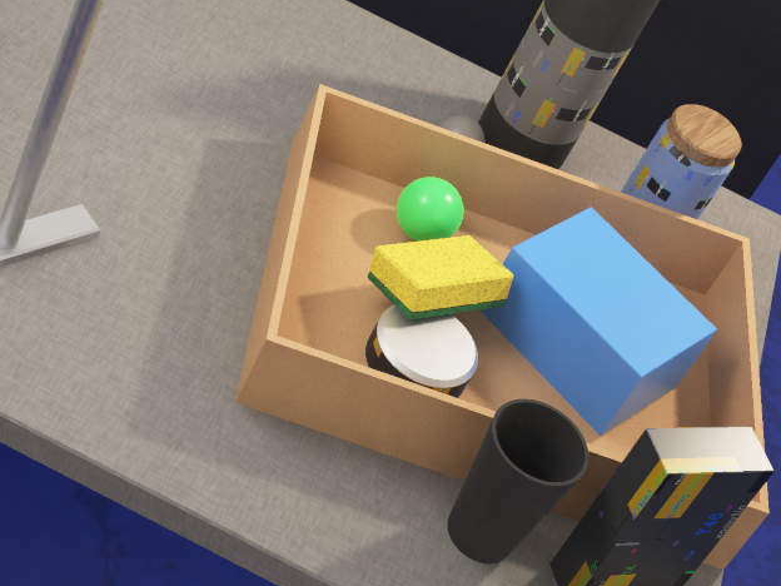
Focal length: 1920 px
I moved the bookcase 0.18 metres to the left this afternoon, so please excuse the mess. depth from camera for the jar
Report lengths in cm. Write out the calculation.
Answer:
Physical span ~ 6.9 cm
Edges: (652, 141), (721, 185)
Apparent span = sqrt((721 - 652)**2 + (185 - 141)**2) = 82 px
Depth = focal length * physical span / apparent span = 1920 * 6.9 / 82 = 161.6 cm
